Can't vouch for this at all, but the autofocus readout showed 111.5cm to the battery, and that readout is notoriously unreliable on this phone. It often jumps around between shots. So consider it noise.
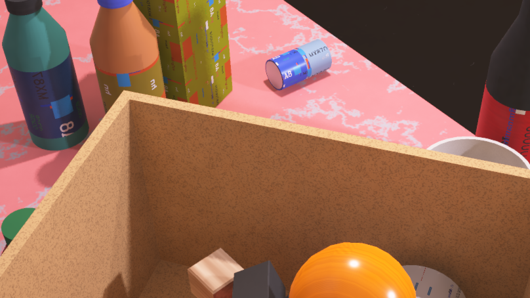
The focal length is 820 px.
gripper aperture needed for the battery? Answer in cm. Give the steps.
Distance ≈ 82.7 cm
Opposite edges: (292, 49), (305, 79)
Span in pixels = √((305 − 292)² + (79 − 49)²) = 33 px
True span = distance × span in pixels ÷ focal length = 82.7 × 33 ÷ 820 = 3.3 cm
